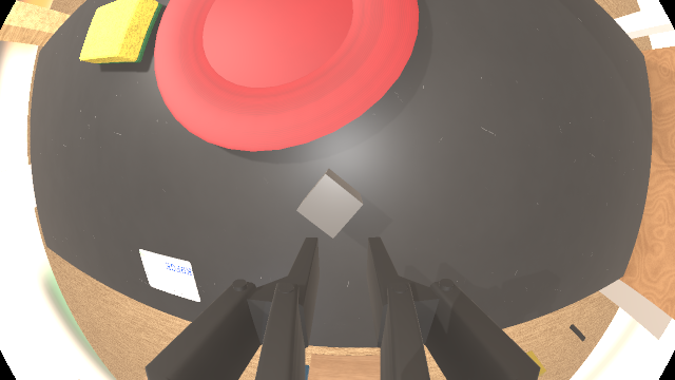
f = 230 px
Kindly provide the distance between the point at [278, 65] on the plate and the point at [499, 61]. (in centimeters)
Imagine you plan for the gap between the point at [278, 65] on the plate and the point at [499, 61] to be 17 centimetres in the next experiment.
19 cm

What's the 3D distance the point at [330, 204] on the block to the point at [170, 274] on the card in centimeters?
21.3 cm

